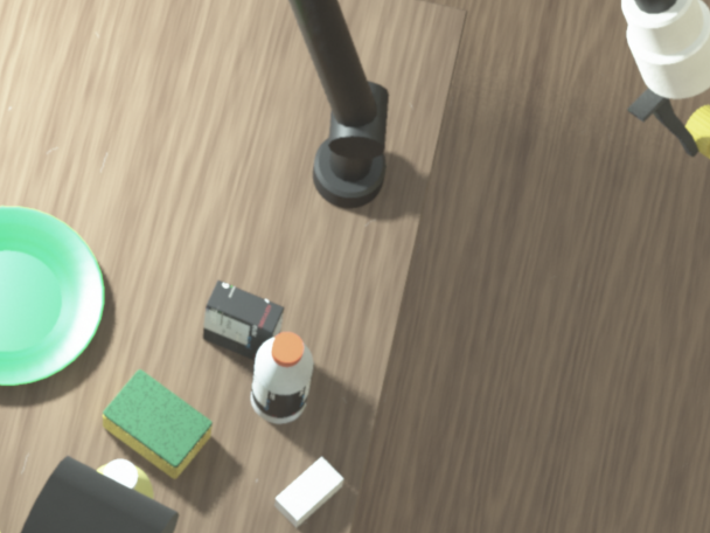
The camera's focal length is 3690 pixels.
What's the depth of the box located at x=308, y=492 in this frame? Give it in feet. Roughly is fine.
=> 11
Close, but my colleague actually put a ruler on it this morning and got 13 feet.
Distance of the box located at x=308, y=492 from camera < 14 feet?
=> yes
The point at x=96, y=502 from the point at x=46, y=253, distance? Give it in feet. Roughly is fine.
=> 3
